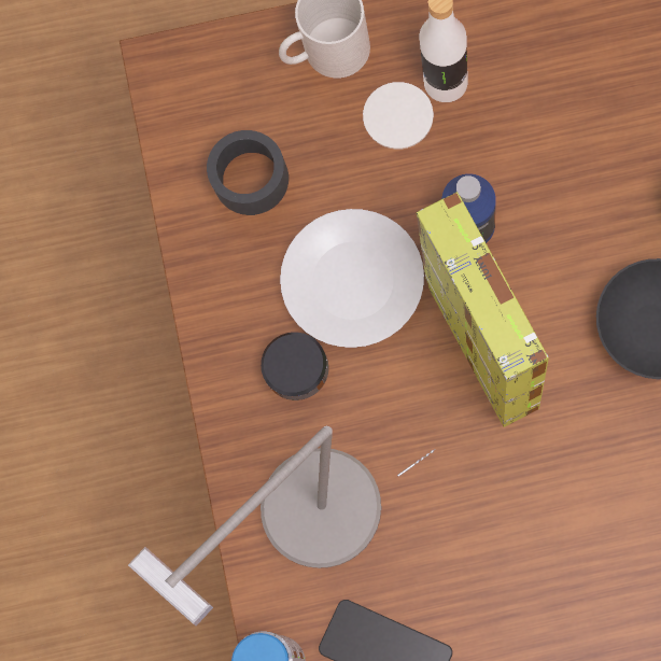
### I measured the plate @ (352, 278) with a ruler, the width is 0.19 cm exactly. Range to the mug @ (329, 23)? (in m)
1.96 meters

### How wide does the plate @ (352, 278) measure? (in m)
0.19 cm can't be right. It looks like about 0.19 meters.

